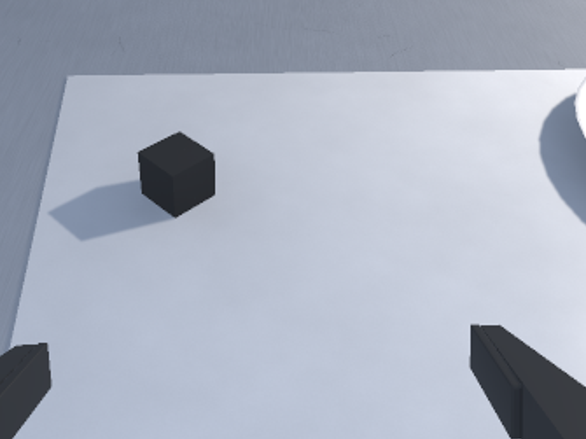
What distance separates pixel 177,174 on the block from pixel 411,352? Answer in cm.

12.3 cm

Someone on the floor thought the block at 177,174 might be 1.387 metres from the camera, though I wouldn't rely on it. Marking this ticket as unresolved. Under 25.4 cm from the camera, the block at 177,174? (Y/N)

N

